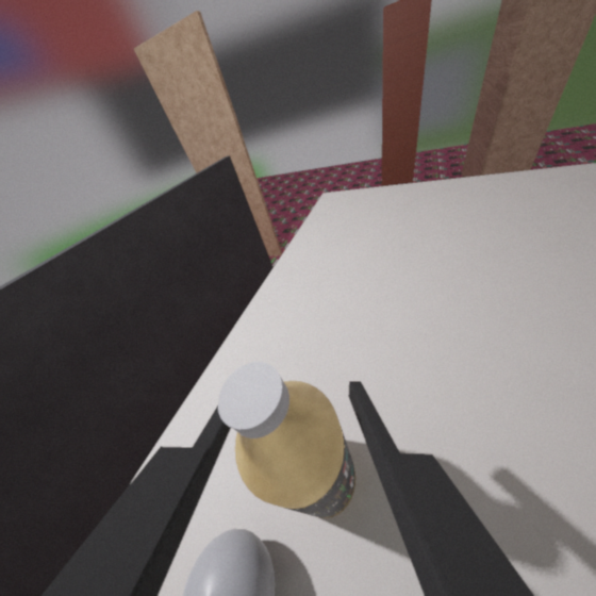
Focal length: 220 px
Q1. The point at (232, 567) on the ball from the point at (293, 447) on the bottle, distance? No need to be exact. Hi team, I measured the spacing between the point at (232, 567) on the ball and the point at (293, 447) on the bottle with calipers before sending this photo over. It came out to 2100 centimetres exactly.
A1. About 13 centimetres, going by the photo. Is 2100 centimetres a typo?

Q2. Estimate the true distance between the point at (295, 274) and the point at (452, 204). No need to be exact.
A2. 41 centimetres.

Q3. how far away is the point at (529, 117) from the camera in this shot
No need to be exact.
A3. 159 centimetres.

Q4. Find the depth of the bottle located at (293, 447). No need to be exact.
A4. 11 centimetres.

